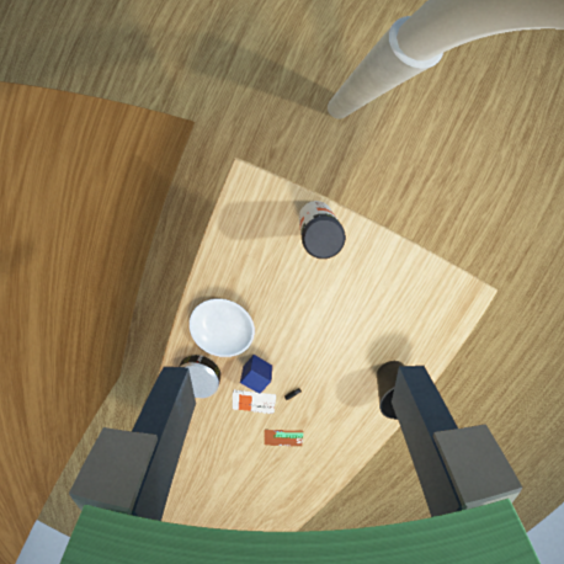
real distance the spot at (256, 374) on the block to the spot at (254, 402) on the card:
123 mm
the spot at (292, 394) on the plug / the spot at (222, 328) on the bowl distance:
190 mm
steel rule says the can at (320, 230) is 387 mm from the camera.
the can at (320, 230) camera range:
387 mm
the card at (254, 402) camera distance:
655 mm
